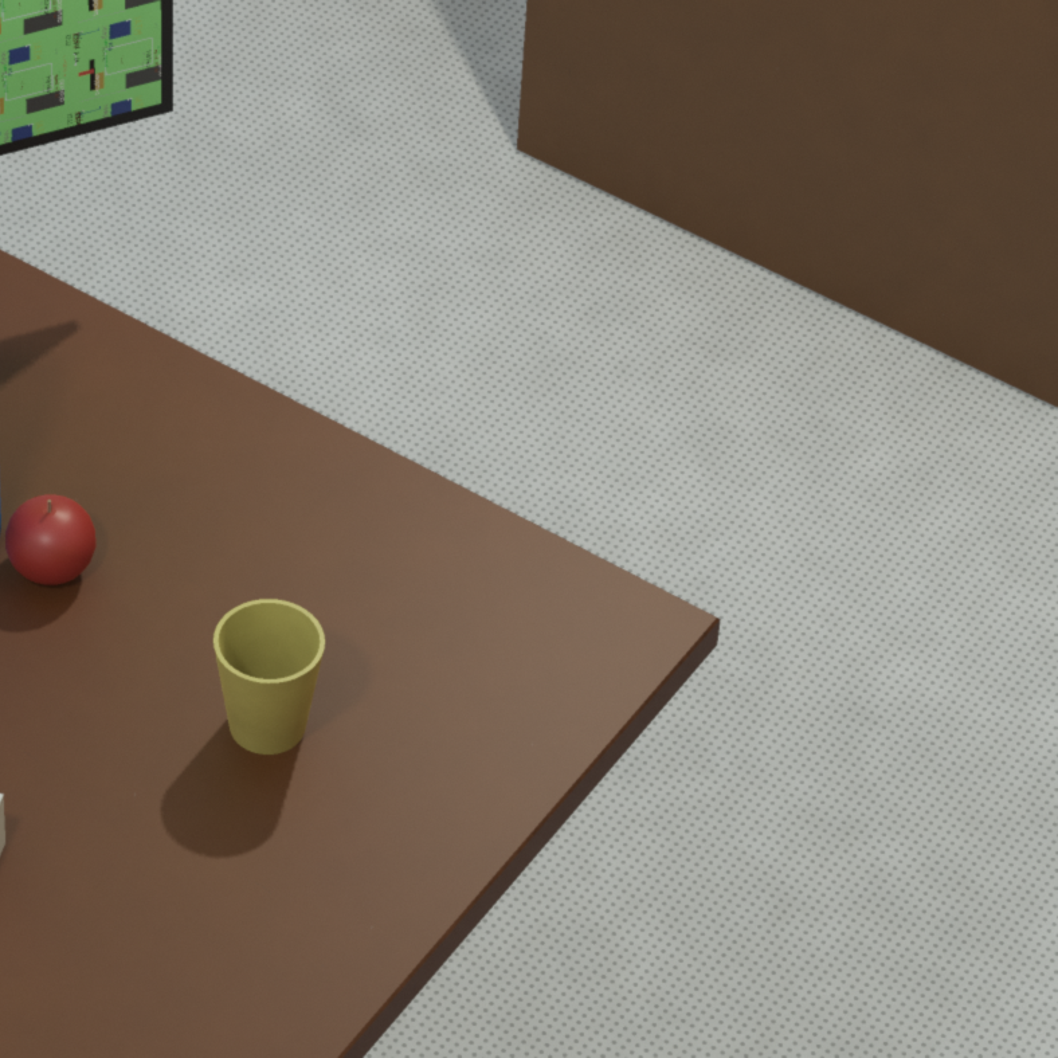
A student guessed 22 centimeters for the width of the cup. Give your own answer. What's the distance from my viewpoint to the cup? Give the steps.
Physical size ≈ 6.2 cm
Edge pixels: (222, 685), (319, 667)
Size in the image = √((319 − 222)² + (685 − 667)²) = 99 px
Focal length ≈ 4860 px
Depth = focal length × physical size / size in the image = 4860 × 6.2 / 99 = 304.4 cm
